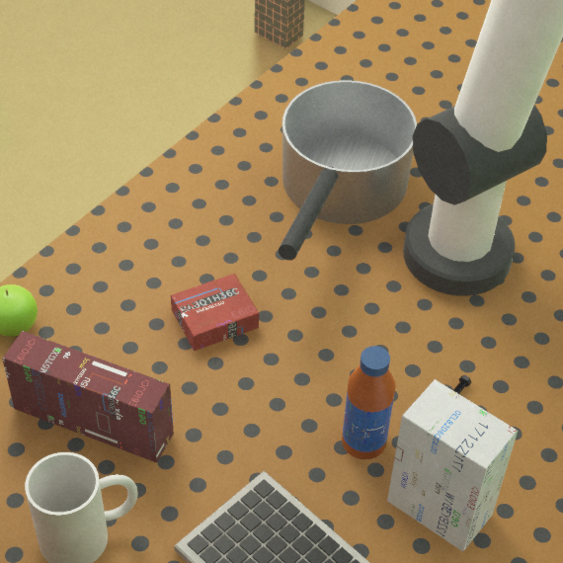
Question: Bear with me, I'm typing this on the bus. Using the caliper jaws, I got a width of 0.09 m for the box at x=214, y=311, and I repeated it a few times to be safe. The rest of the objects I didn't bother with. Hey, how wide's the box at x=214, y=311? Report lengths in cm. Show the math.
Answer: Real size = 9.0 cm (given)
So the width is 9.0 cm.
